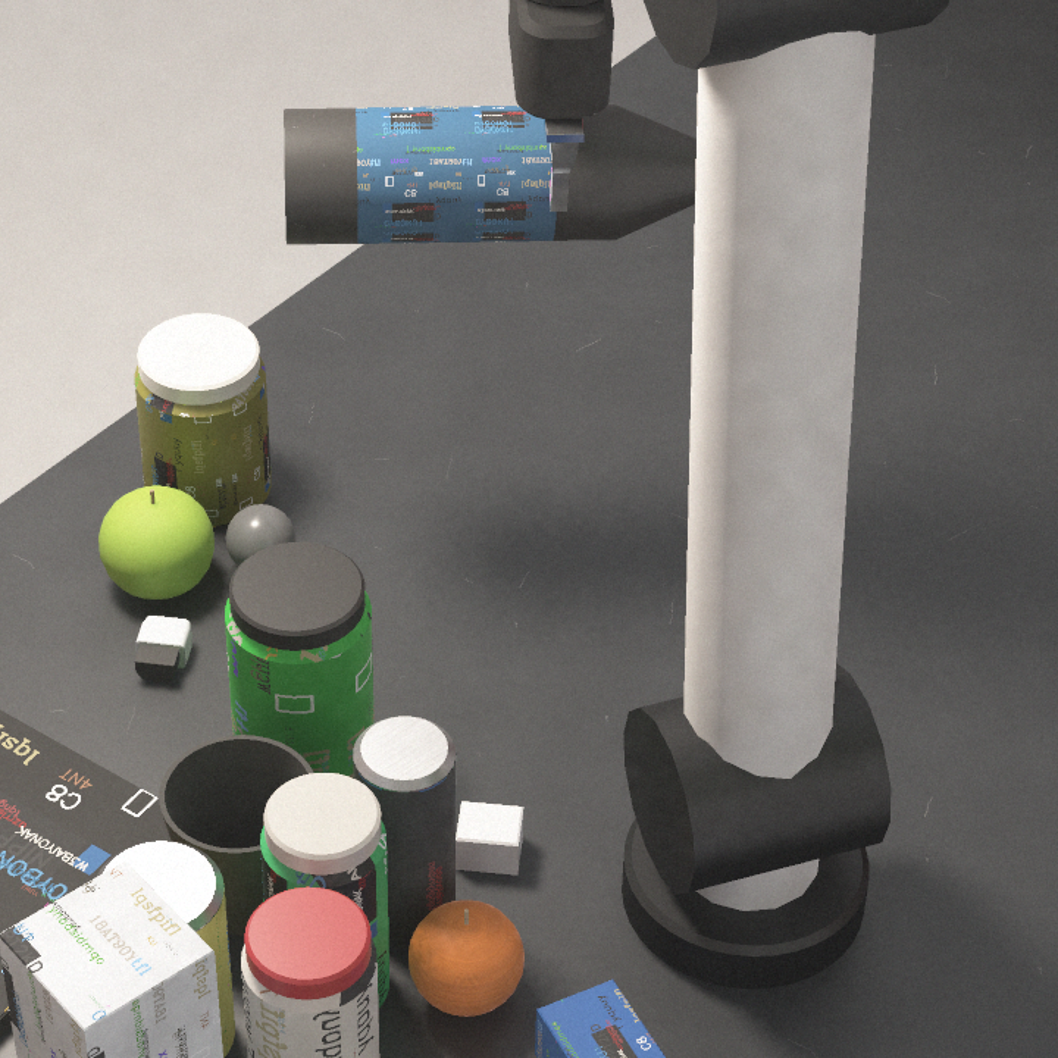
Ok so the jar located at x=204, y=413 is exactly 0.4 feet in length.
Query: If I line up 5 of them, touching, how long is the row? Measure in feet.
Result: 2
